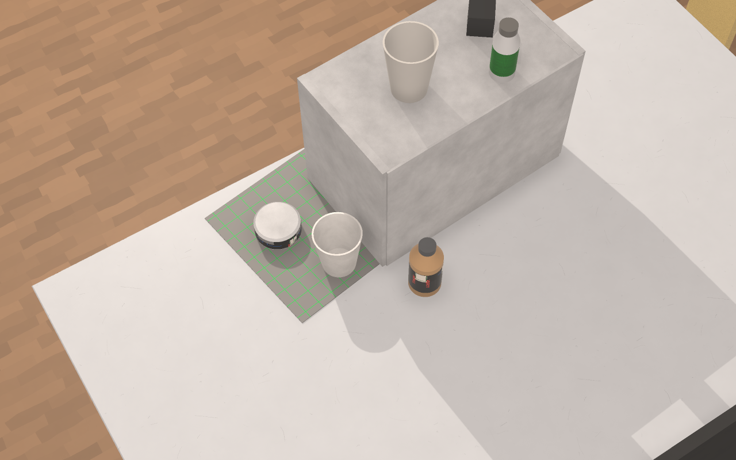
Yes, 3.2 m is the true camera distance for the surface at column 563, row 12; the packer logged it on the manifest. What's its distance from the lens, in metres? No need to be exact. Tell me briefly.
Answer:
You said it's 3.2 m.
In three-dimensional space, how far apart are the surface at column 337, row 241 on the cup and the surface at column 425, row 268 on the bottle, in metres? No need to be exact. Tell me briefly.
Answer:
I get 0.2 m.
